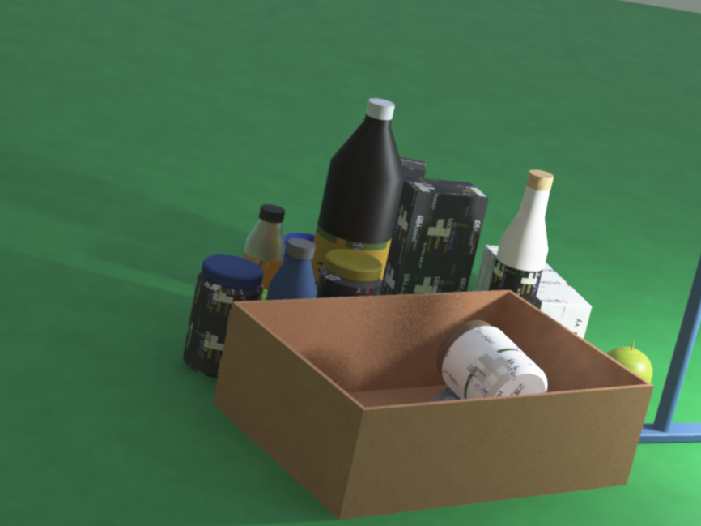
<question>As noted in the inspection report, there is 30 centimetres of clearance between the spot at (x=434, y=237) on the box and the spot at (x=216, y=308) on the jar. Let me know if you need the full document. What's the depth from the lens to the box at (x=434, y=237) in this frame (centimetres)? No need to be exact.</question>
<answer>Depth: 184 centimetres.</answer>
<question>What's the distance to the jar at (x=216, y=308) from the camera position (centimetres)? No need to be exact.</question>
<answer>The camera is 162 centimetres from the jar at (x=216, y=308).</answer>
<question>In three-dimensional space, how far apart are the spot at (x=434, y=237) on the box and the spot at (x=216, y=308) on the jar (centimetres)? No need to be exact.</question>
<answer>I get 30 centimetres.</answer>
